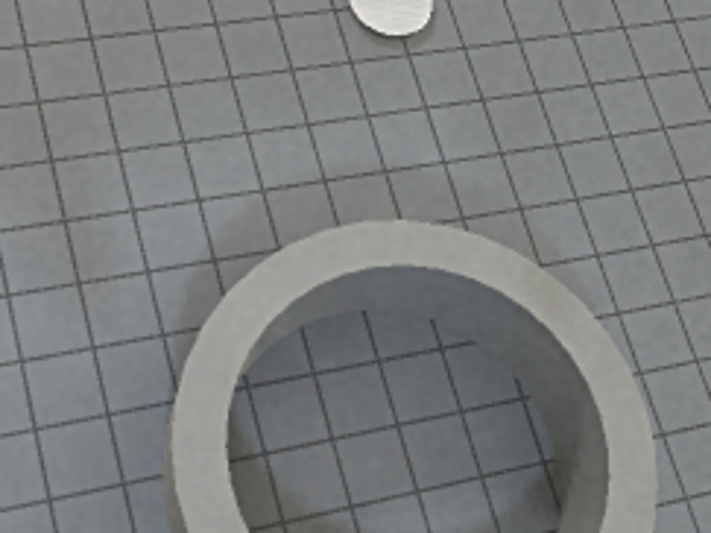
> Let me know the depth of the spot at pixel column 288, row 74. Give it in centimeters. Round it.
27 centimeters
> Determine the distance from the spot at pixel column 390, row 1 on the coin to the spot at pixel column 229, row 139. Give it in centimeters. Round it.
6 centimeters
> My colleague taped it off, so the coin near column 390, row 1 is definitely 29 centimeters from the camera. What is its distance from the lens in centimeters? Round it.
29 centimeters
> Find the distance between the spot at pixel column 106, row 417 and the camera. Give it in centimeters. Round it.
23 centimeters
